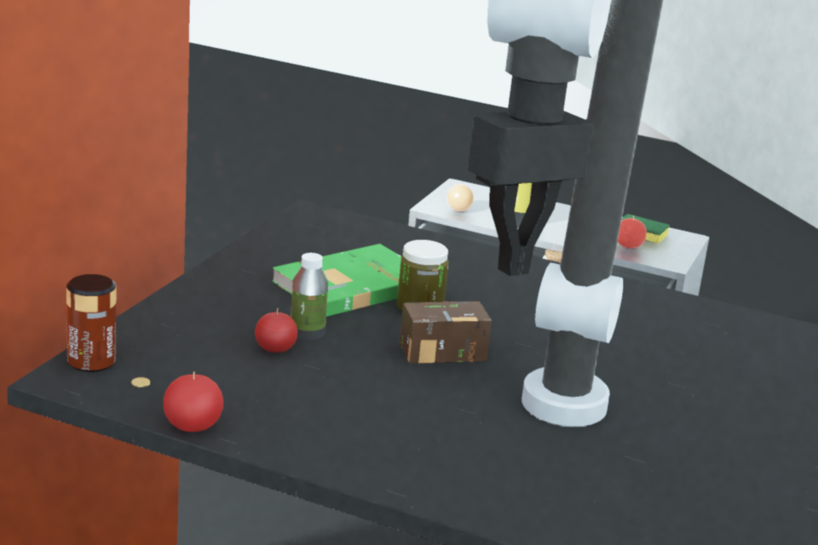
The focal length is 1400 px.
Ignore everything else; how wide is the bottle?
~5 centimeters
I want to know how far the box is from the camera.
~203 centimeters
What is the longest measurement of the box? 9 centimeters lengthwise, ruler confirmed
9 centimeters
